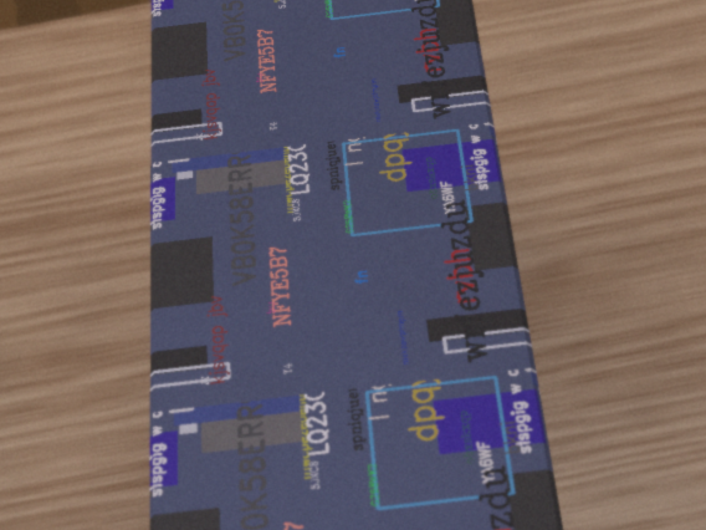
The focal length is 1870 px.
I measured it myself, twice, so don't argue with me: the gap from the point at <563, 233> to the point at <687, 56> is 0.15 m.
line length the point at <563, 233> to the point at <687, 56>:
0.15 m
